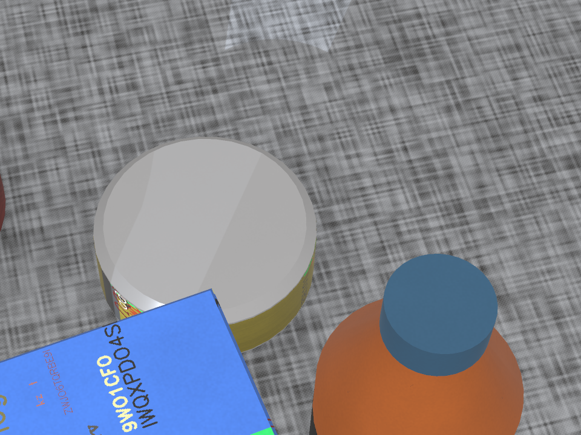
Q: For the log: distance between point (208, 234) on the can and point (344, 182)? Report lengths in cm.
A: 8cm
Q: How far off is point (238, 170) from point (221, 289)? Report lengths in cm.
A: 5.3cm
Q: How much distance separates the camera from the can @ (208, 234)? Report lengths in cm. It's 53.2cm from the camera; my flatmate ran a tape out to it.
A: 53.2cm
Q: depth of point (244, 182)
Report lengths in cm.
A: 54.5cm
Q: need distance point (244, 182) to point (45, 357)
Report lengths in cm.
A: 24.4cm
